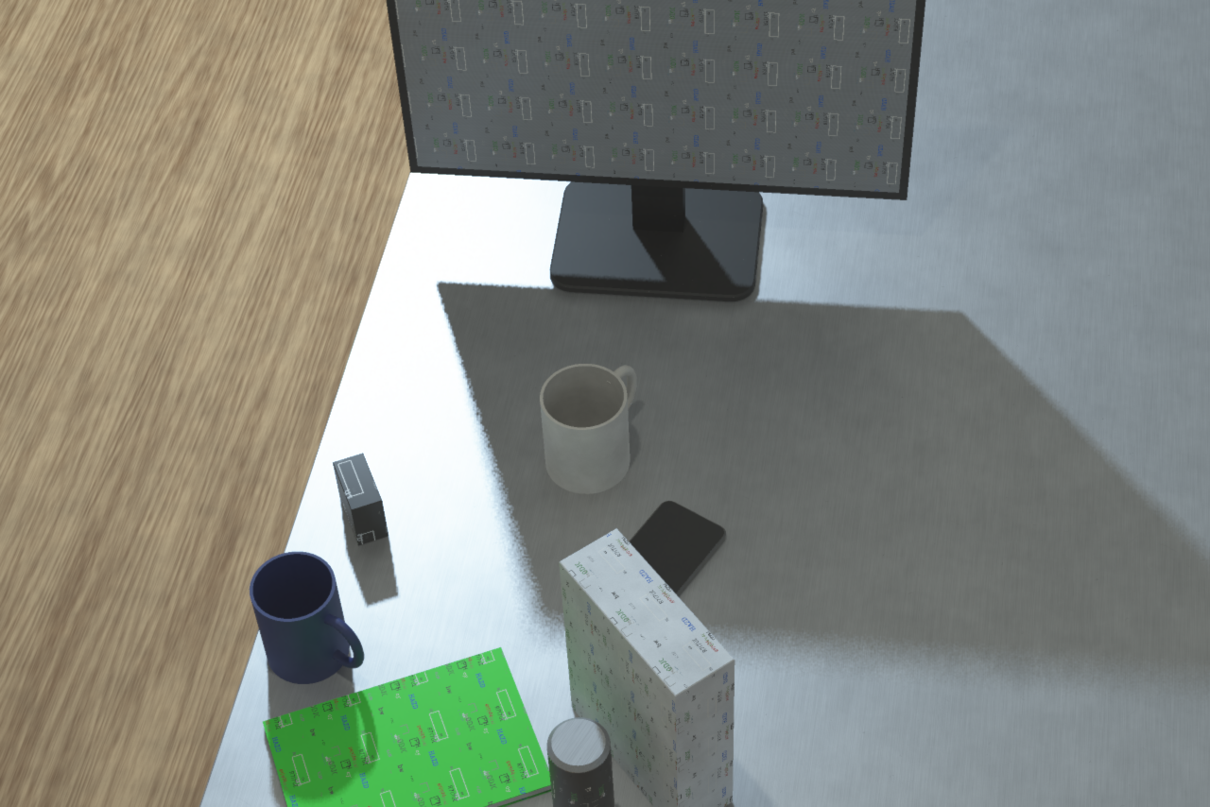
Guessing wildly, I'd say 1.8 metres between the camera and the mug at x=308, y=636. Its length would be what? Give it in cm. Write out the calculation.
Depth ≈ 201.6 cm
Endpoints: (278, 554), (324, 679)
Apparent span = sqrt((324 - 278)^2 + (679 - 554)^2) = 133 px
Focal length ≈ 2200 px
Real span = depth * apparent span / focal length = 201.6 * 133 / 2200 = 12.2 cm
